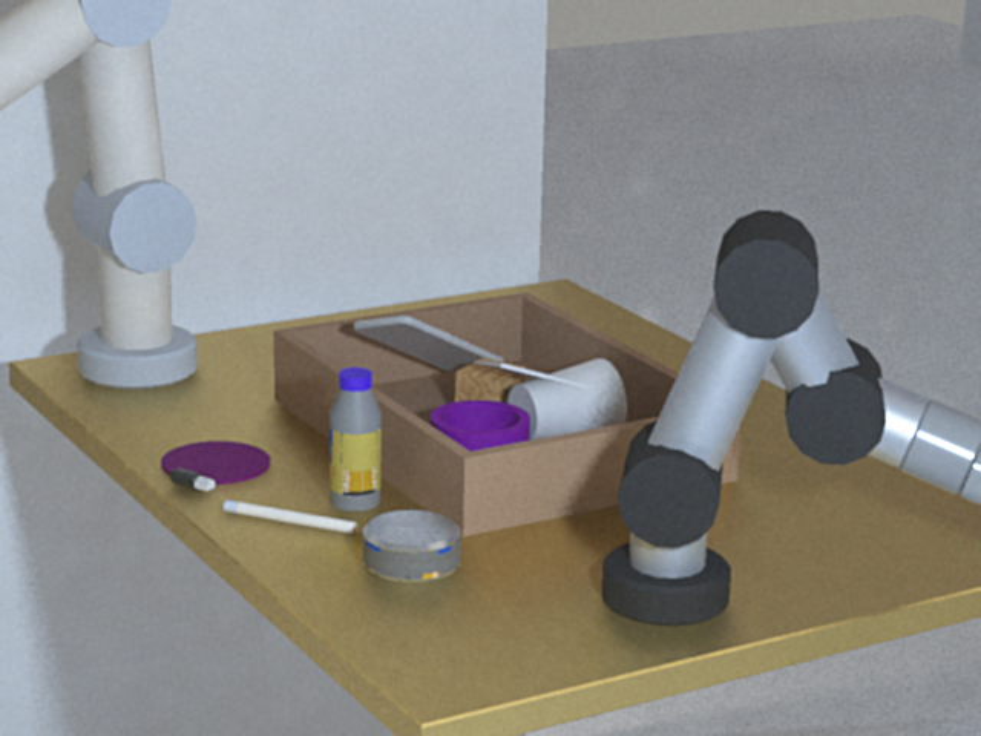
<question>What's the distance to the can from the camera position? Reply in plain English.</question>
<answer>It's roughly 2.02 meters from the lens.</answer>
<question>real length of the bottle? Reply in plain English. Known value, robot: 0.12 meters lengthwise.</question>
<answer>0.12 meters.</answer>
